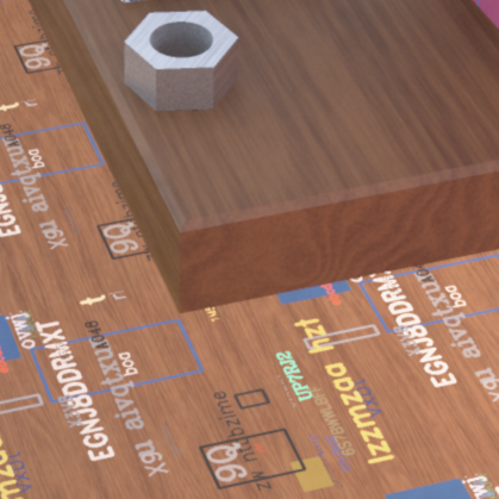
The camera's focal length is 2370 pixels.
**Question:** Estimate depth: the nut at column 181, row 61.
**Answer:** around 60.6 cm

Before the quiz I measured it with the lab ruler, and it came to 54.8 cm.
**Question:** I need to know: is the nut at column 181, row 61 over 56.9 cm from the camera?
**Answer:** no

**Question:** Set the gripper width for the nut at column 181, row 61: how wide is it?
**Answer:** around 2.6 cm

